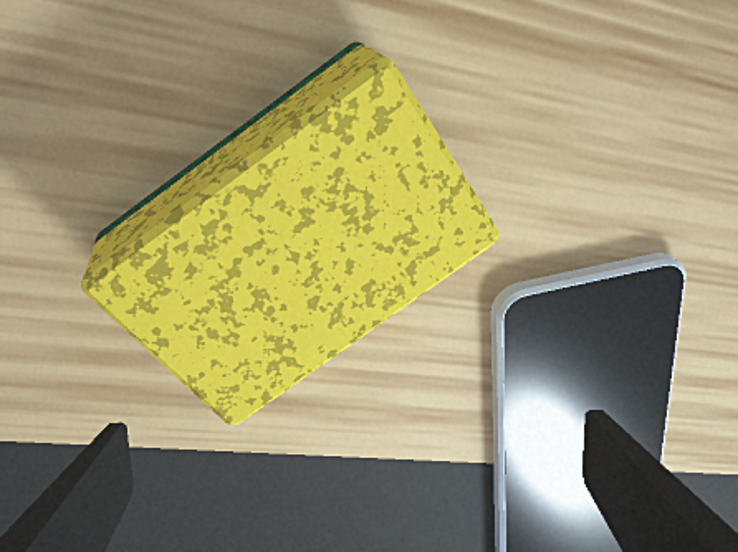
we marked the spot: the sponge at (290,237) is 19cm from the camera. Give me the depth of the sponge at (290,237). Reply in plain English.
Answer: The camera is 19cm from the sponge at (290,237).
